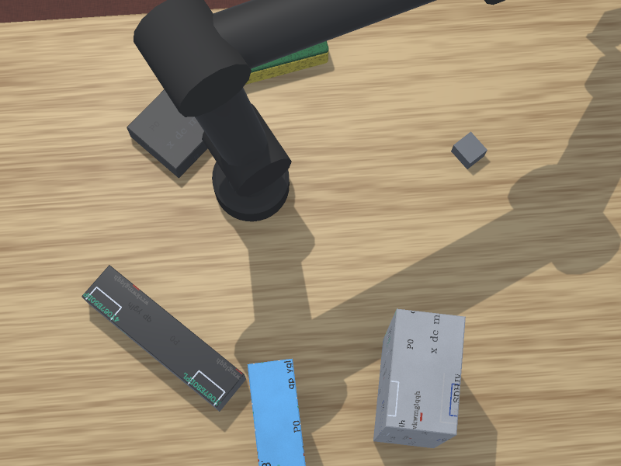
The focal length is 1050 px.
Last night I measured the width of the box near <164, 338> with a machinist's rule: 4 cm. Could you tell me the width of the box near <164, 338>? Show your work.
True size ≈ 4.0 cm (given)
There's nothing to calculate: the width is 4.0 cm.
